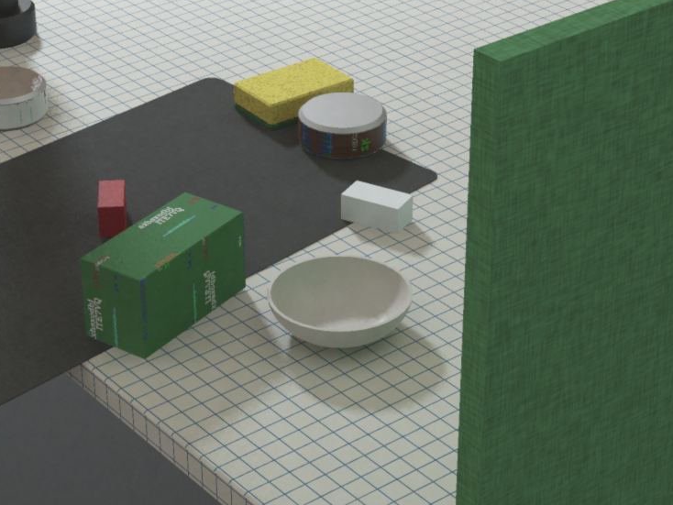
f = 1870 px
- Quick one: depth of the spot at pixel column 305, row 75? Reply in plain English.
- 1.88 m.
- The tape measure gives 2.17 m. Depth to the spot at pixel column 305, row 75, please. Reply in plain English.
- Based on your figure, 2.17 m.
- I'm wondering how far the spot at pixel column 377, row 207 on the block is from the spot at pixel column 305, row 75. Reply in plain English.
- Straight line: 0.31 m.
